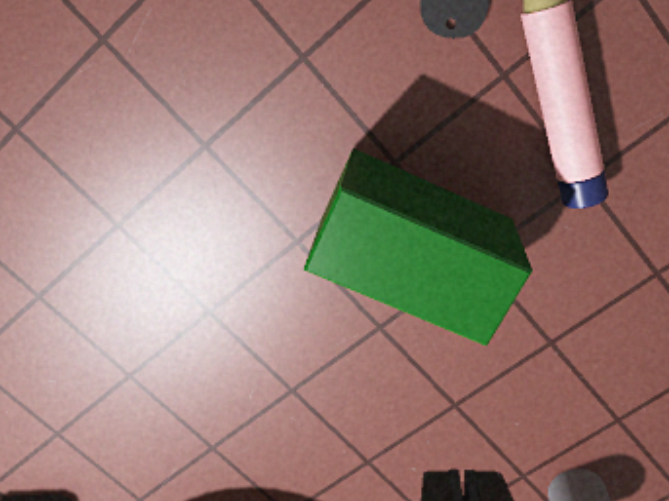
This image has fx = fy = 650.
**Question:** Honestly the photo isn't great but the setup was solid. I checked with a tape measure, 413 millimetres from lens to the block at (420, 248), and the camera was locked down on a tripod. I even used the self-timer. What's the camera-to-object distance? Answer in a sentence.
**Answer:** The stated value is 413 millimetres.

